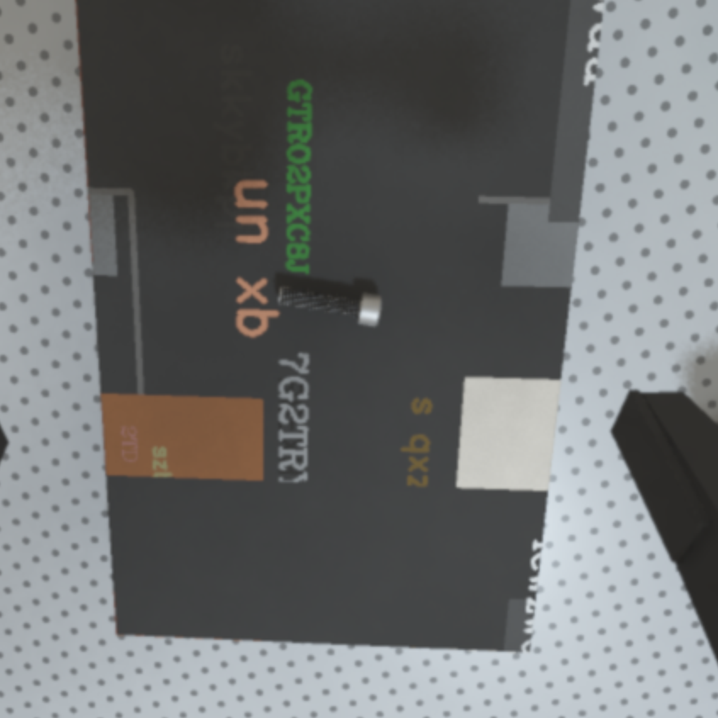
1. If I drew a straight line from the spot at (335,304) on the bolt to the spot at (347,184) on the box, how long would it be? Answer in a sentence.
It's about 1.4 inches.
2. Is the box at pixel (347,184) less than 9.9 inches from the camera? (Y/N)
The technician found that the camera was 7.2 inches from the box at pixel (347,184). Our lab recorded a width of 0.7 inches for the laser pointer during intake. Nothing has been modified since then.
Y
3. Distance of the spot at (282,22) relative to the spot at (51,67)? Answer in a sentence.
I get 3.5 inches.
